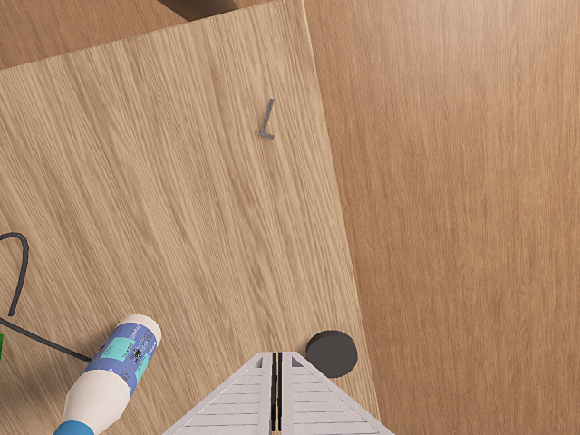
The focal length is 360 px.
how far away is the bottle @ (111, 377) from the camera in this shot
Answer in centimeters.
~32 cm
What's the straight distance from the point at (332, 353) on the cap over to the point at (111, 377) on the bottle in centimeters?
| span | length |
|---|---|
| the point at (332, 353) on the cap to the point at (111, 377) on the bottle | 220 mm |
22 cm
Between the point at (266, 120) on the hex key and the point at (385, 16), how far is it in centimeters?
~92.1 cm
